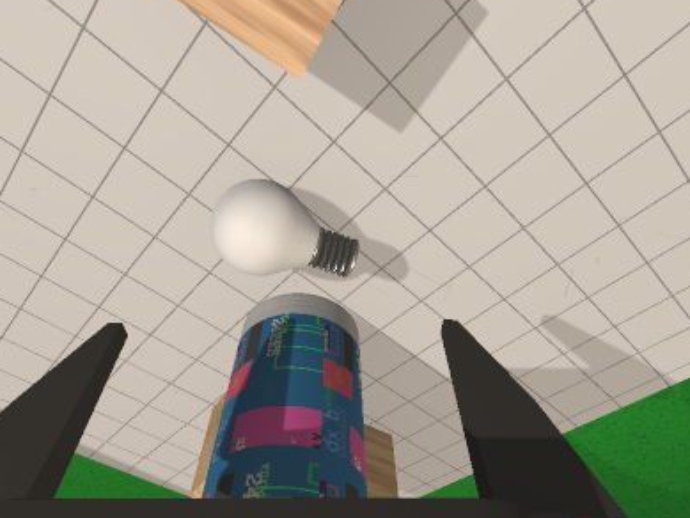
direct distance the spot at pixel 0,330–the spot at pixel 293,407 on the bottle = 7 inches
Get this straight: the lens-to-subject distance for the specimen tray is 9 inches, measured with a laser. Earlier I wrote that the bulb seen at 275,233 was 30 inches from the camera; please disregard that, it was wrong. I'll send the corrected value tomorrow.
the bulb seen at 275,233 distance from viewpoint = 6.1 inches
